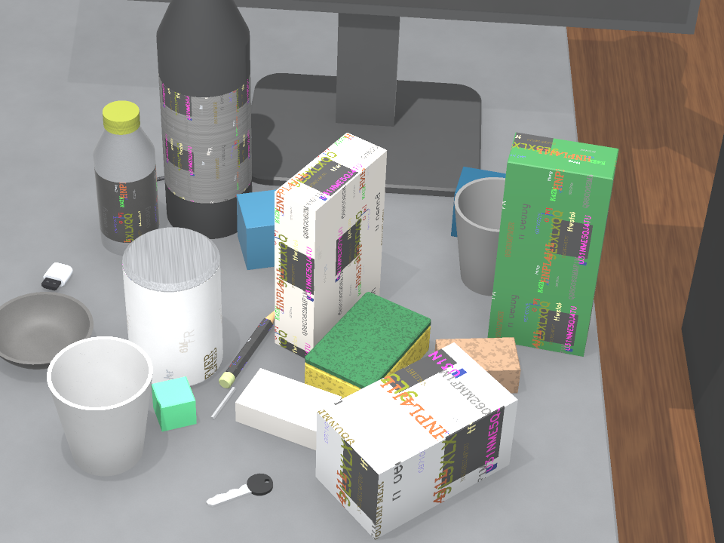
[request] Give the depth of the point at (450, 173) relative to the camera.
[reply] Approximately 1.5 m.
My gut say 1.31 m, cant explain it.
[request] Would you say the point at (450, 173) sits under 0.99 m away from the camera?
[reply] No.
